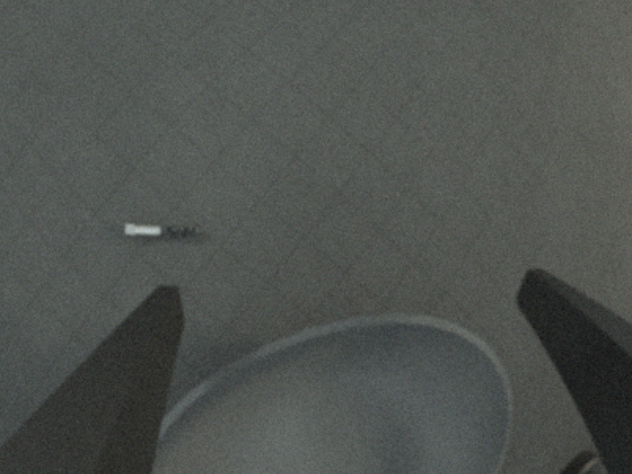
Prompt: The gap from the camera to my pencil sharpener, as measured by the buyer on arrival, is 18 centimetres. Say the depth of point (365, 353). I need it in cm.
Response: ~13 centimetres.

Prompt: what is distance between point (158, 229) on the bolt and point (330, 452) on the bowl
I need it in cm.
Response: ~12 centimetres.

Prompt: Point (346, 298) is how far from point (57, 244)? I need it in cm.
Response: ~12 centimetres.

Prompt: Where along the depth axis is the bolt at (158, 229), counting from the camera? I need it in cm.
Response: ~11 centimetres.

